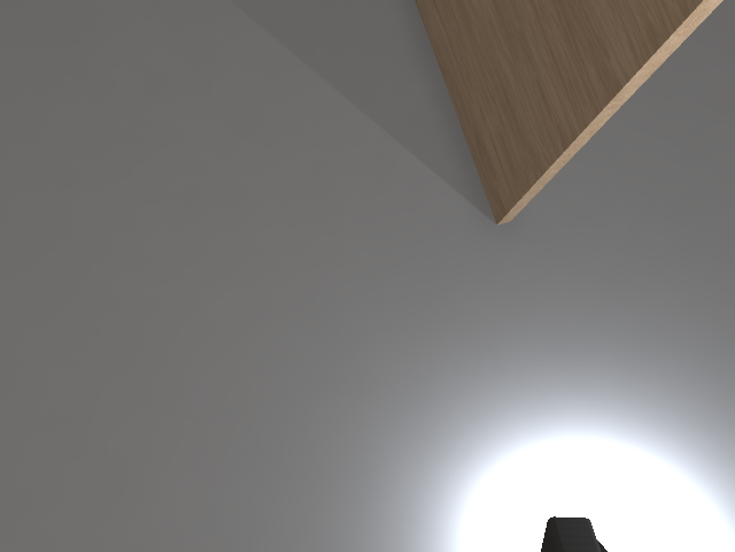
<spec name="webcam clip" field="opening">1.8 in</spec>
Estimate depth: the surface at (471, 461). 32.5 in
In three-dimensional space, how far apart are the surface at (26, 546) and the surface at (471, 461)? 20.2 in
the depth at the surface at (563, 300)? 35.2 in
